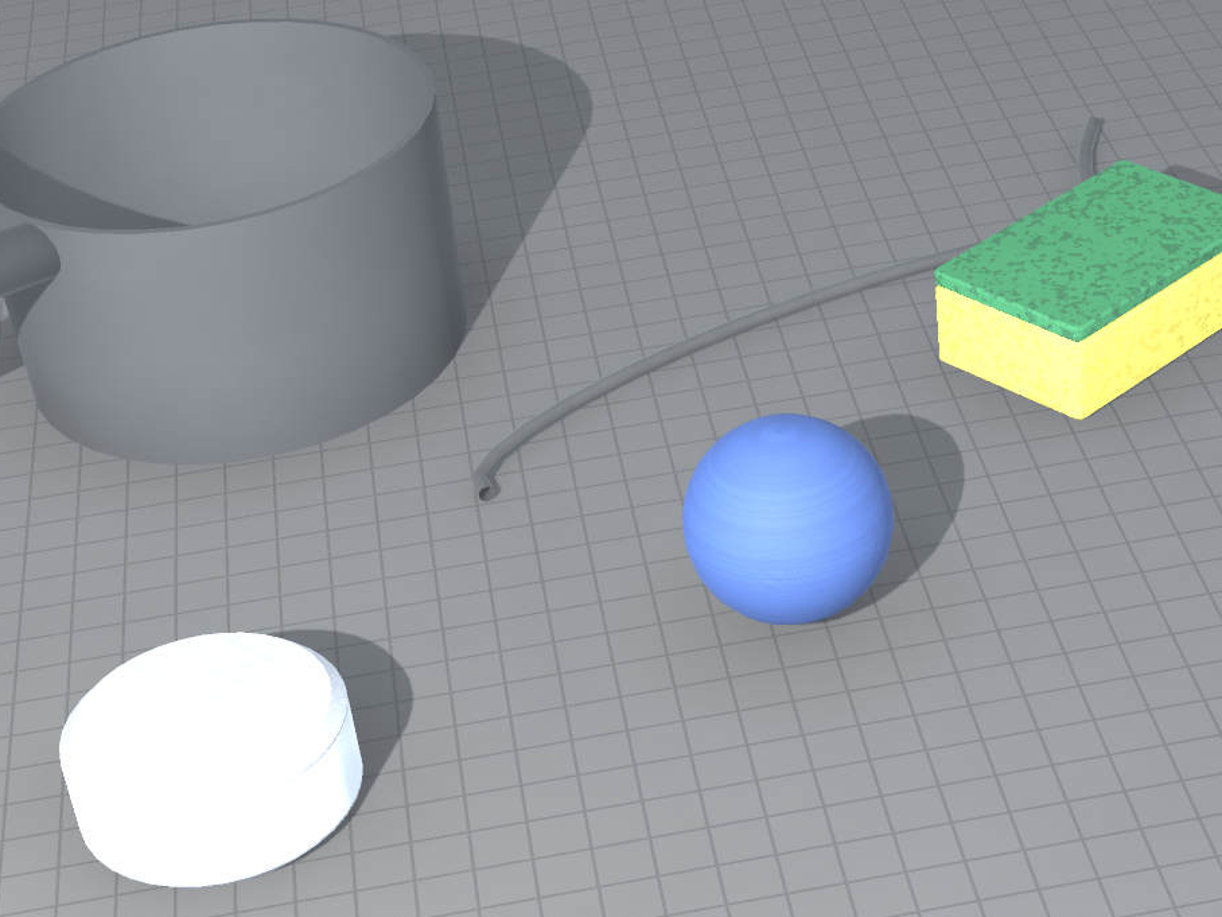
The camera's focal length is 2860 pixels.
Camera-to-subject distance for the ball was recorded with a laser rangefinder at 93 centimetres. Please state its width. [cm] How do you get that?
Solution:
Distance = 93.0 cm (your figure)
Opposite edges: (683, 519), (892, 519)
Size in pixels = 892 - 683 = 209 px
Actual size = distance * size in pixels / focal length = 93.0 * 209 / 2860 = 6.8 cm
